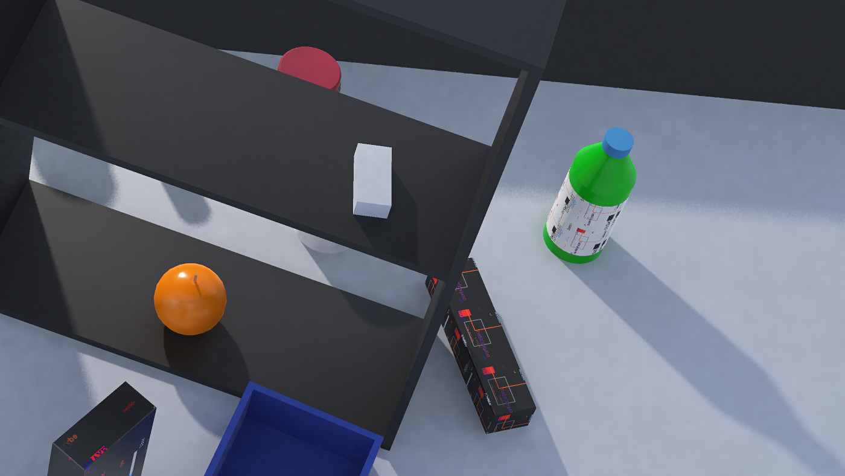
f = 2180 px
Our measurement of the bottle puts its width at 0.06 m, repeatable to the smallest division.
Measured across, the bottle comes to 0.06 m.
